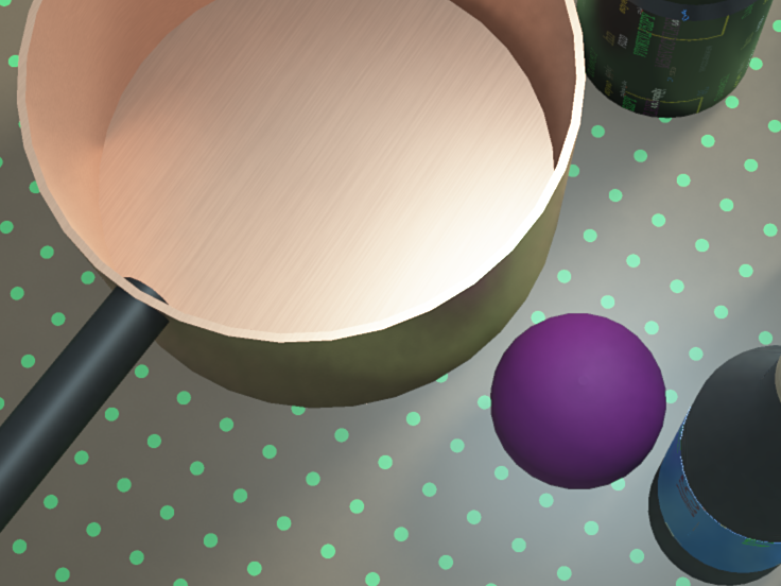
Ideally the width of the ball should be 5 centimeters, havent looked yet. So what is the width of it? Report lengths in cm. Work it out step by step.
Depth ~ 65.0 cm
Opposite edges: (490, 401), (665, 401)
Apparent size = 665 - 490 = 175 px
Focal length ~ 1760 px
True size = depth * apparent size / focal length = 65.0 * 175 / 1760 = 6.5 cm
